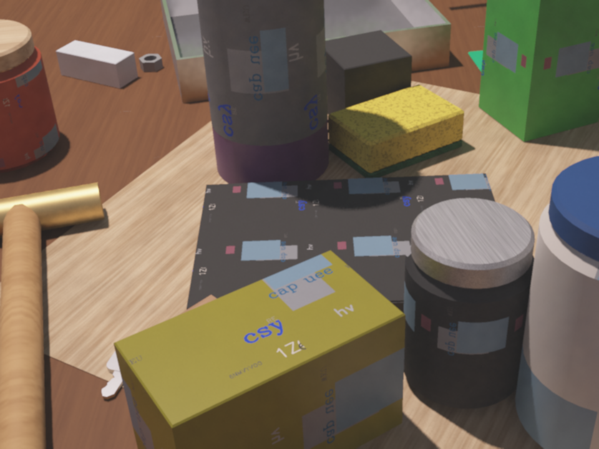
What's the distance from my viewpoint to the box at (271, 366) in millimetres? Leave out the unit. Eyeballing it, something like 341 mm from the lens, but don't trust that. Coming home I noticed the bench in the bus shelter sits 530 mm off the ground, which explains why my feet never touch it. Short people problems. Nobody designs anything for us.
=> 386
